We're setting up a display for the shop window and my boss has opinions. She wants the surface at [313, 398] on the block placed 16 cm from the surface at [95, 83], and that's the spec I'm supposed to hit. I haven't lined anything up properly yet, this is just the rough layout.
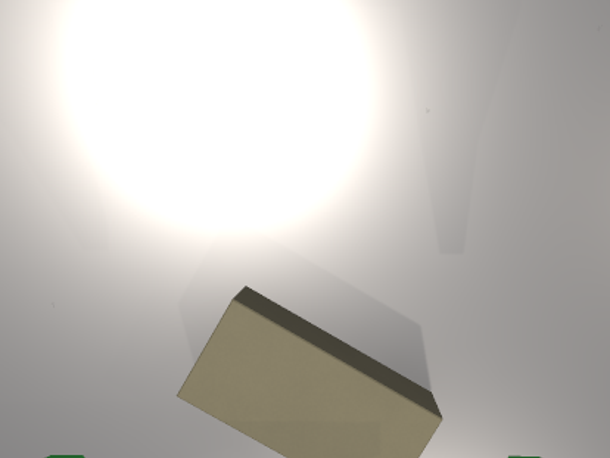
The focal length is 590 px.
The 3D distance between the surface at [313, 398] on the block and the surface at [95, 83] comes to 11 cm.
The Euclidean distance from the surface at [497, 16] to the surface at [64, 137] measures 13.1 cm.
